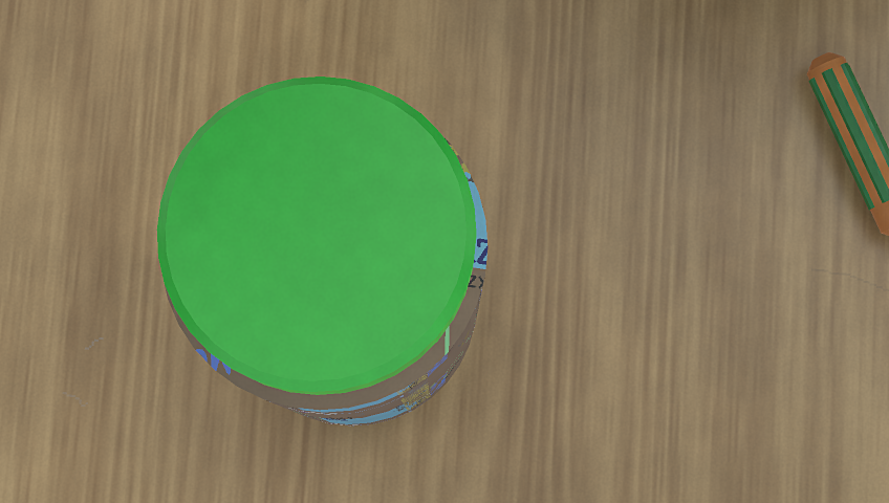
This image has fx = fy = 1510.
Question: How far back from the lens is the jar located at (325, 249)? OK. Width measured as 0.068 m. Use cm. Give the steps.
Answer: Actual size ≈ 6.8 cm (given)
Endpoints: (162, 200), (481, 292)
Apparent size = √((481 - 162)² + (292 - 200)²) = 332 px
Distance = focal length · actual size / apparent size = 1510 · 6.8 / 332 = 30.9 cm
